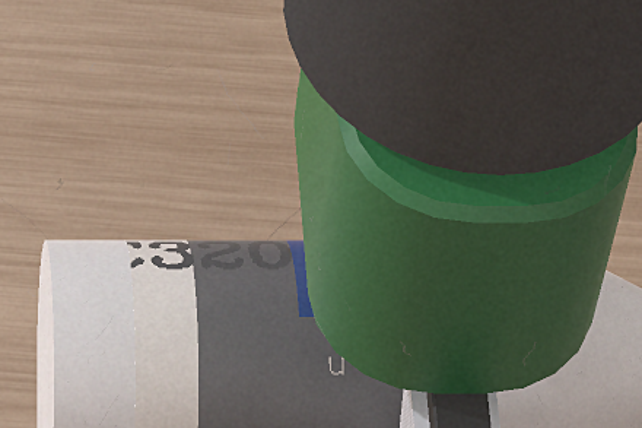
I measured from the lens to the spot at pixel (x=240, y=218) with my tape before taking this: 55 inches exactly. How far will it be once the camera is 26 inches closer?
29 inches

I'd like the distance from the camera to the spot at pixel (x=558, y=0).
39 inches

